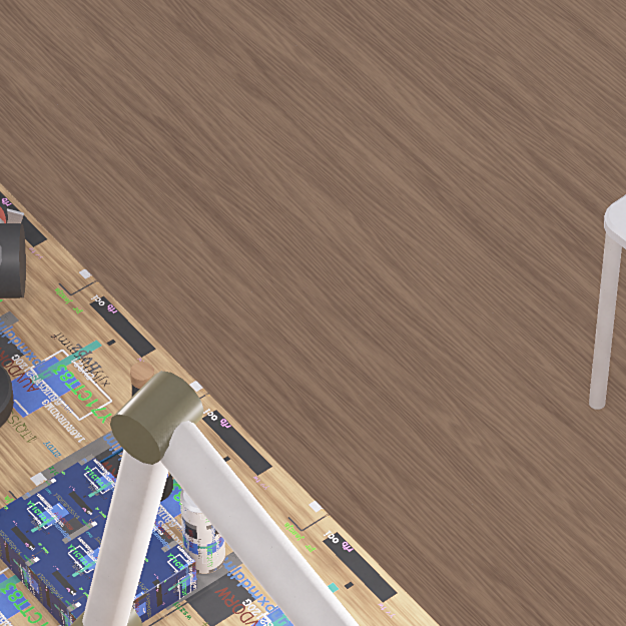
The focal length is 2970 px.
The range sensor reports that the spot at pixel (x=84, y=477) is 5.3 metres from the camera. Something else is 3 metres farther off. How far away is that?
It works out to 8.3 metres.
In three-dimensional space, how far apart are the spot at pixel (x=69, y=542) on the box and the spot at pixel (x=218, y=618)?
A string stretched from the spot at pixel (x=69, y=542) on the box to the spot at pixel (x=218, y=618) would measure 0.29 metres.
